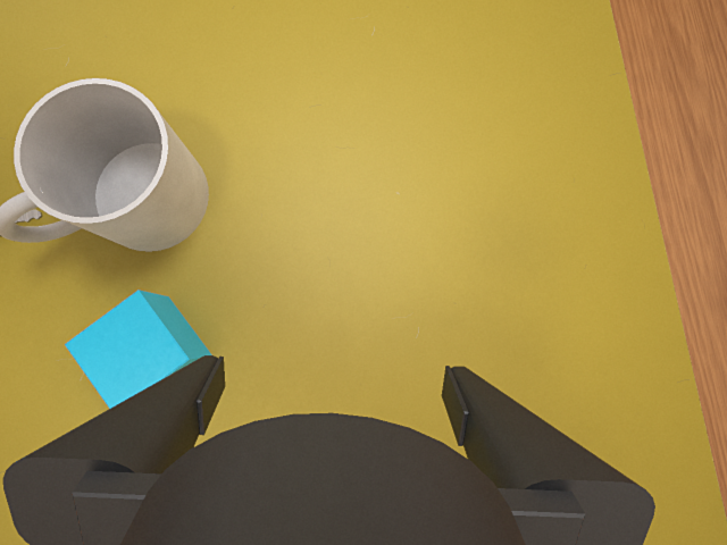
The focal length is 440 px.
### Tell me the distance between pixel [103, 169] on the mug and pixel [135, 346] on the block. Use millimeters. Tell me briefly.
About 140 millimeters.

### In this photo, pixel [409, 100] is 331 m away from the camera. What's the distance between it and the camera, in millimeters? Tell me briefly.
About 331 millimeters, going by the photo. Is 331 m a typo?

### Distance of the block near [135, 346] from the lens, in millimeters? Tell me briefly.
About 244 millimeters.

